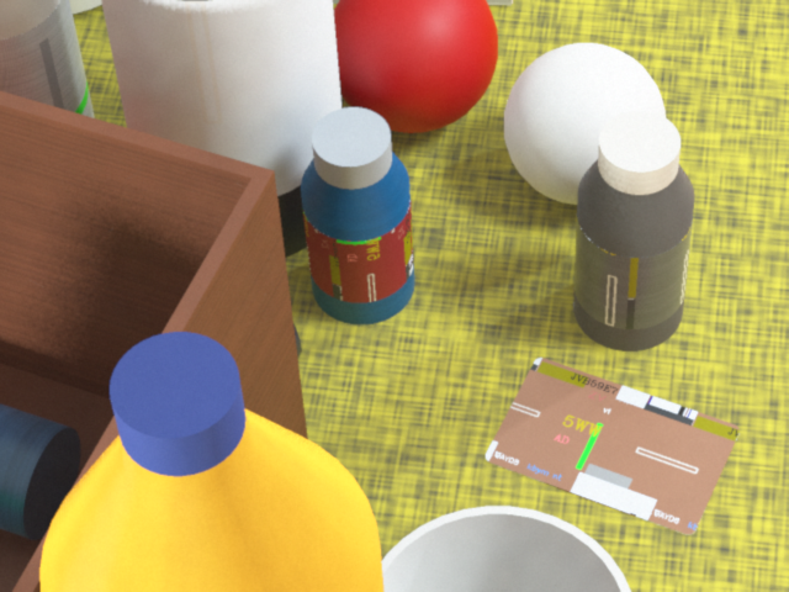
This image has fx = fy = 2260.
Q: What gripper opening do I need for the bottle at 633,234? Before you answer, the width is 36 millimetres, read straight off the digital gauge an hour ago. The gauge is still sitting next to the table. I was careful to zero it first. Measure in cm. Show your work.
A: Real size = 3.6 cm (your figure)
Answer: 3.6 cm
